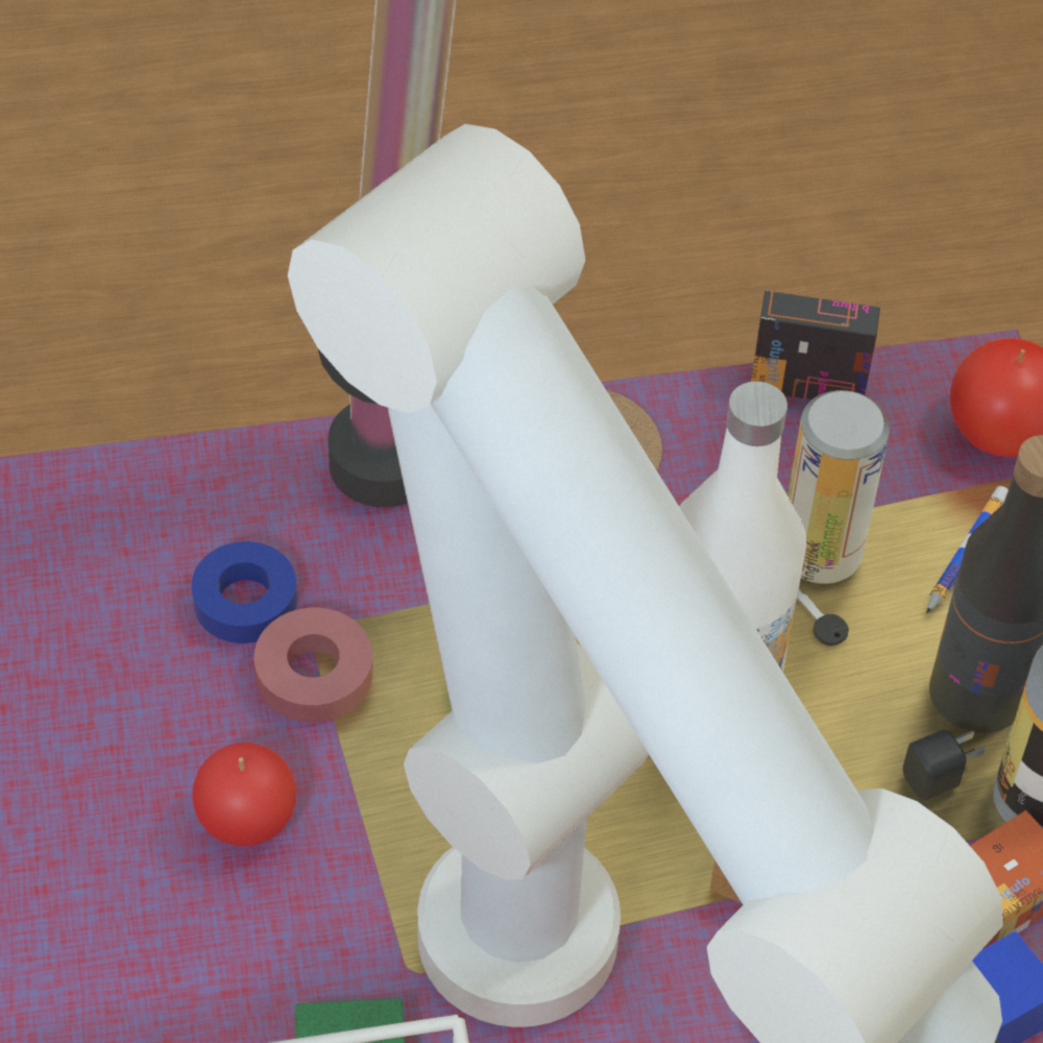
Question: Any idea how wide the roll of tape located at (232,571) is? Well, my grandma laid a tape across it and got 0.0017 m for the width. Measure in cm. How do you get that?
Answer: 0.0017 m can't be right, so I'll go by the picture.
Distance ≈ 167.9 cm
Opposite edges: (193, 596), (295, 588)
Size in the image = √((295 − 193)² + (596 − 588)²) = 102 px
Focal length ≈ 2720 px
Real size = distance × size in the image / focal length = 167.9 × 102 / 2720 = 6.3 cm
